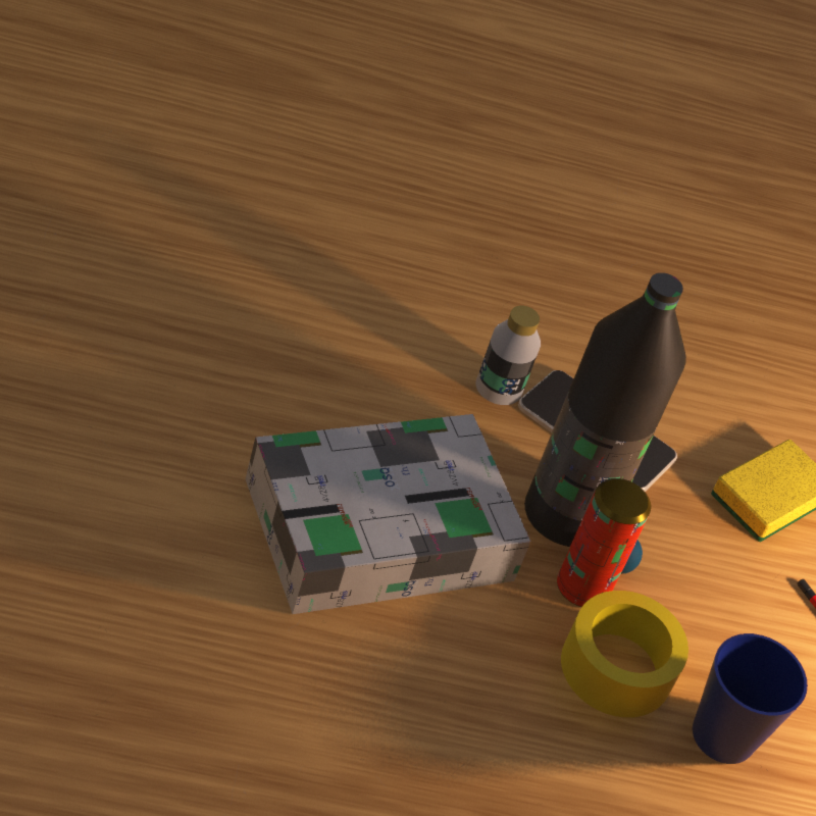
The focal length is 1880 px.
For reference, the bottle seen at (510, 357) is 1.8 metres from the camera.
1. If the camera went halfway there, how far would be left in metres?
0.9 metres
